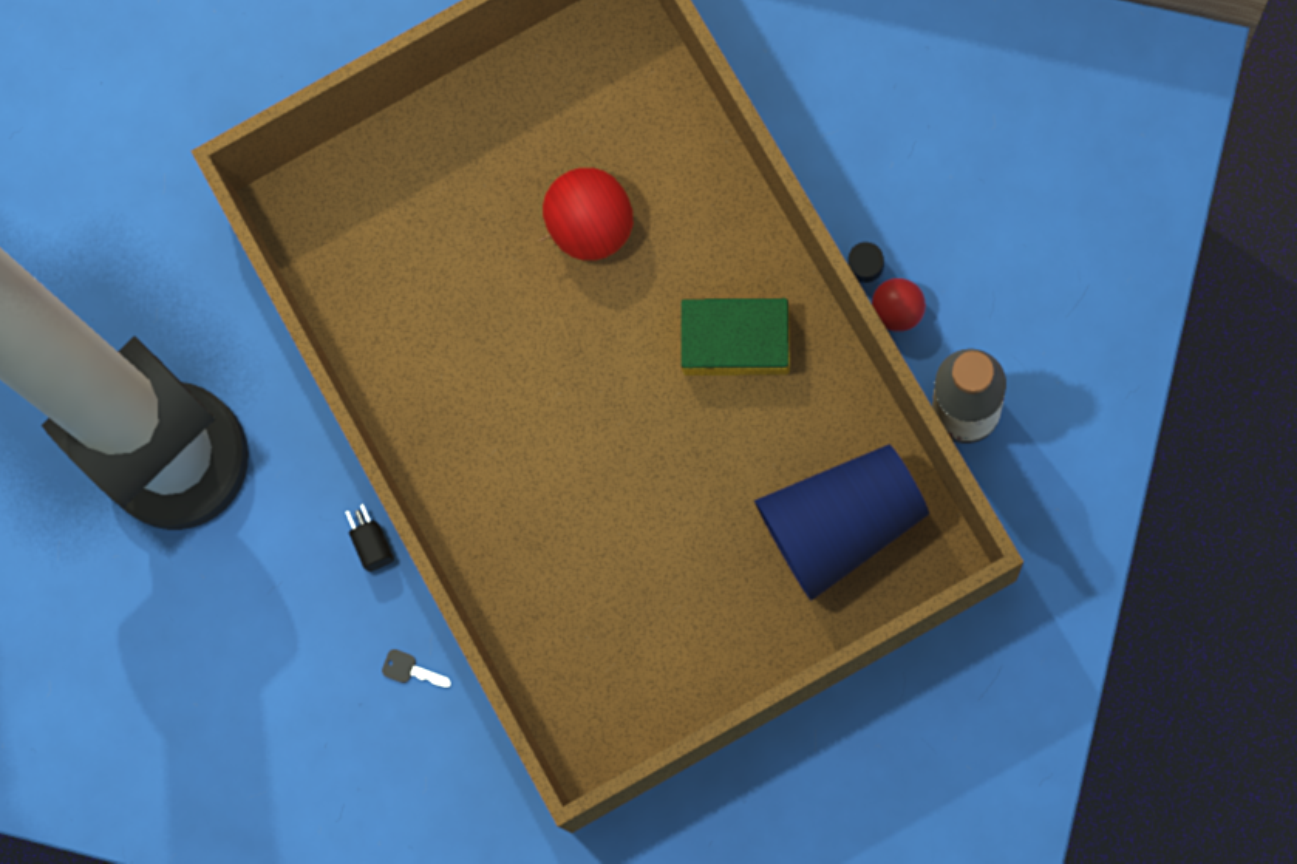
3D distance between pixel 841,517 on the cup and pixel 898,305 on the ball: 0.6 feet.
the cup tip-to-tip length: 0.4 feet.
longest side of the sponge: 0.3 feet.
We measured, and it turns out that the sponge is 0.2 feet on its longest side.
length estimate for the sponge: 0.2 feet.
